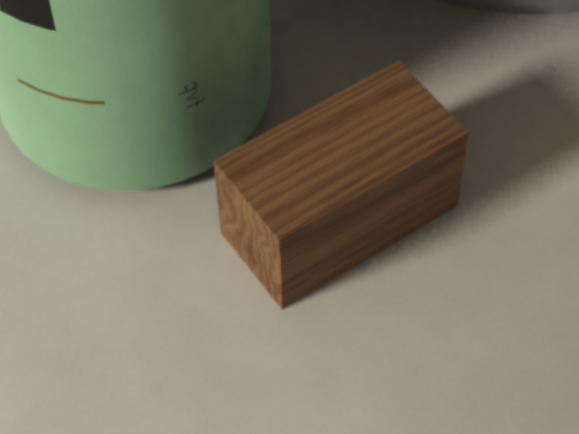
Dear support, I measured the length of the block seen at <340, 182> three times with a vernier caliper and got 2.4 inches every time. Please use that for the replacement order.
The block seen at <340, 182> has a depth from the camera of 12.7 inches.
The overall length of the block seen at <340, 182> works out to 2.4 inches.
